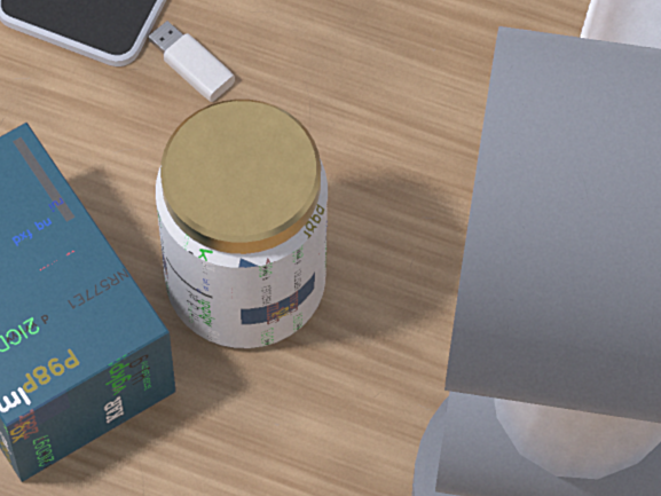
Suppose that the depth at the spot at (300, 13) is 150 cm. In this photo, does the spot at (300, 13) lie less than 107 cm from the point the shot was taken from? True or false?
false

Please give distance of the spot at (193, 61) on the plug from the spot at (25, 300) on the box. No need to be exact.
21 cm

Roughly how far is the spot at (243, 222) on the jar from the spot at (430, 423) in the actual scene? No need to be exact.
It comes to 15 cm.

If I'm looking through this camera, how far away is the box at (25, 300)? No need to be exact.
133 cm.

